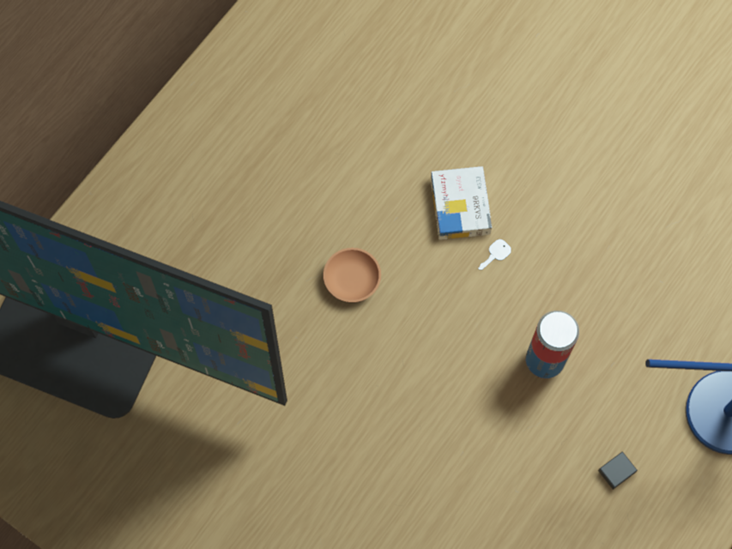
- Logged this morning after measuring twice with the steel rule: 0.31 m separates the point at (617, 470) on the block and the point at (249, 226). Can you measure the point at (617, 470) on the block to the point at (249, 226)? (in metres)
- 0.31 m
